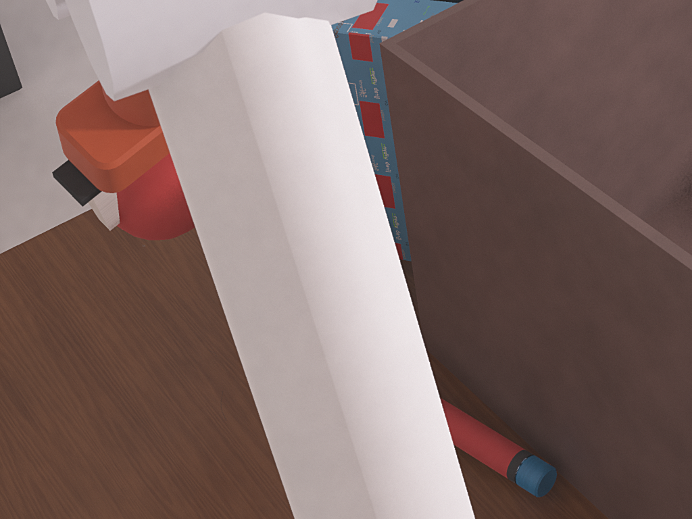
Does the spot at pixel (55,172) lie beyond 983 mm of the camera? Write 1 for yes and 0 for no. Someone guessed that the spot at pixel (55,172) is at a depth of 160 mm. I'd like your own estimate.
0.
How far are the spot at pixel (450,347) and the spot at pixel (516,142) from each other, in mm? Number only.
212
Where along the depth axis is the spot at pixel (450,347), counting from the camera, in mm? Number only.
854
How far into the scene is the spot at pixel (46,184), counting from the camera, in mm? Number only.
2053
